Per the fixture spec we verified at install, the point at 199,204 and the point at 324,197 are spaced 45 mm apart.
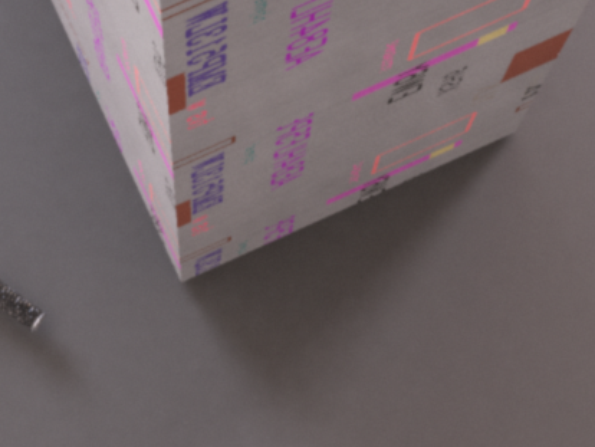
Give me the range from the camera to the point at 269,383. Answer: 389 mm
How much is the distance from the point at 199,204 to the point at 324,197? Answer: 45 mm
